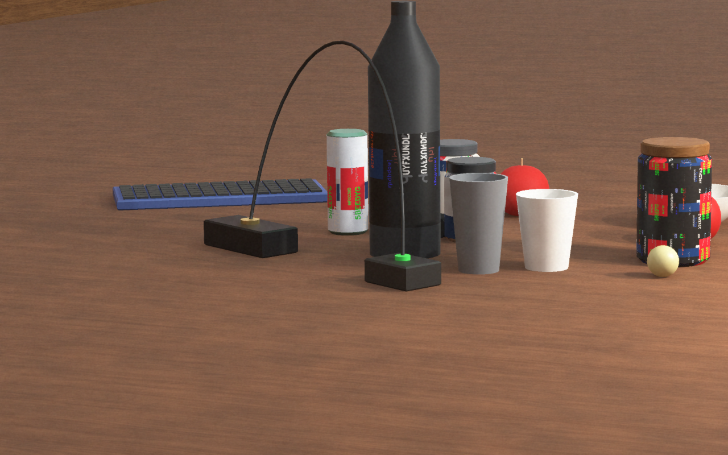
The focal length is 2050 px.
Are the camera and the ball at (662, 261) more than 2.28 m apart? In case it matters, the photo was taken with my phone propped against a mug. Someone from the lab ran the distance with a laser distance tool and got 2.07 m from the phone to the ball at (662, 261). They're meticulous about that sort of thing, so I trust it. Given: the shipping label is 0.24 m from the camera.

no

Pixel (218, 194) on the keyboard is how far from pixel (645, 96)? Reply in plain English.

Going straight from pixel (218, 194) on the keyboard to pixel (645, 96) covers 1.3 m.

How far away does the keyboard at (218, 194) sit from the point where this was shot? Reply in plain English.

In camera coordinates, the keyboard at (218, 194) has a depth of 2.54 m.

